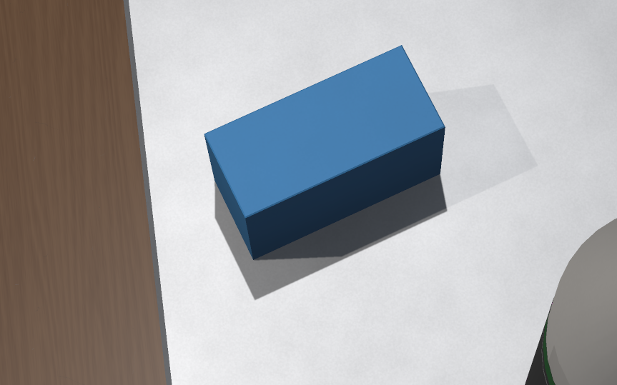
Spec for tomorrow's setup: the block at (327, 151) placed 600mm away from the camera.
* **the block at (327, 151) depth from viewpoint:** 644mm
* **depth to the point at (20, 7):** 1388mm
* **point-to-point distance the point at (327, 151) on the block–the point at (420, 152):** 34mm
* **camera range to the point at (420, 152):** 659mm
